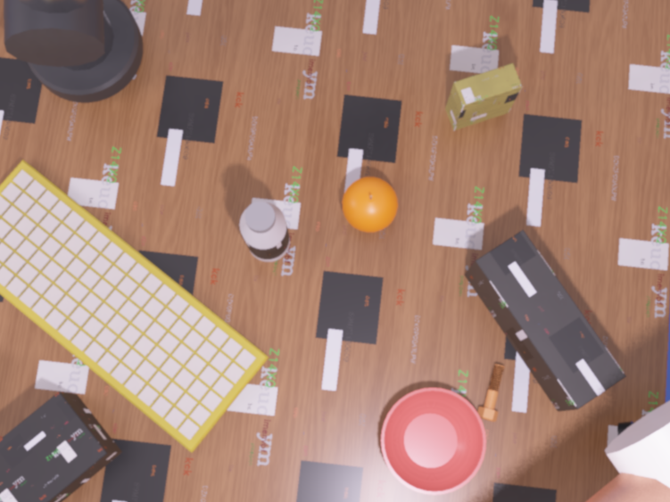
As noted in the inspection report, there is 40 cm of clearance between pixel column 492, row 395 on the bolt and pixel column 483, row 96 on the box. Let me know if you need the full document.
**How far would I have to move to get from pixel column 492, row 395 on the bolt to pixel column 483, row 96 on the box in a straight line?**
Straight line: 40 cm.

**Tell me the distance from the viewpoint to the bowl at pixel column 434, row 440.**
It's 131 cm away.

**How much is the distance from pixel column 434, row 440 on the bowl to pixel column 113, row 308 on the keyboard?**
Straight line: 47.1 cm.

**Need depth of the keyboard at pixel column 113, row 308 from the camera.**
The camera is 133.2 cm from the keyboard at pixel column 113, row 308.

